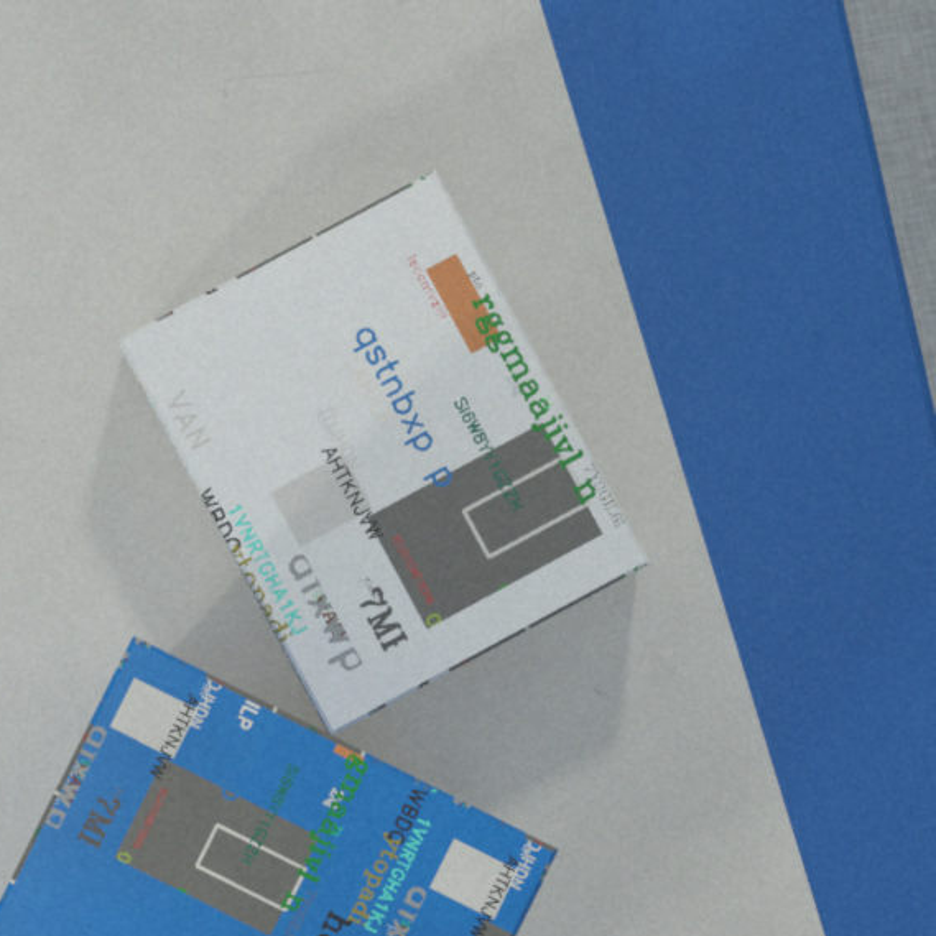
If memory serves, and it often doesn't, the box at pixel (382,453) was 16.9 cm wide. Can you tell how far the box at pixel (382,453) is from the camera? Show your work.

Actual size ≈ 7.0 cm
Opposite edges: (224, 538), (541, 366)
Apparent size = √((541 − 224)² + (538 − 366)²) = 361 px
Focal length ≈ 3720 px
Depth = focal length × actual size / apparent size = 3720 × 7.0 / 361 = 72.1 cm
